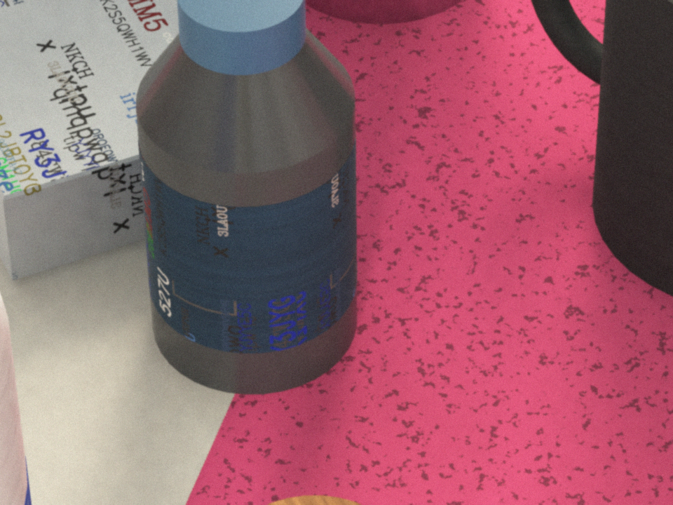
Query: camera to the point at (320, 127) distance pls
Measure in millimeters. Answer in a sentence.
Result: The point at (320, 127) sits about 710 mm away.
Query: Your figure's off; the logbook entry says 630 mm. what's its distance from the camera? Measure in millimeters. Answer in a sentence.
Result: The depth is 630 mm.
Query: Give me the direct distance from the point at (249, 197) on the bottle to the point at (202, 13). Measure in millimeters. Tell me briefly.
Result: 41 mm
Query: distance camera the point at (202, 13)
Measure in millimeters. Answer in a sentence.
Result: The camera is 617 mm from the point at (202, 13).
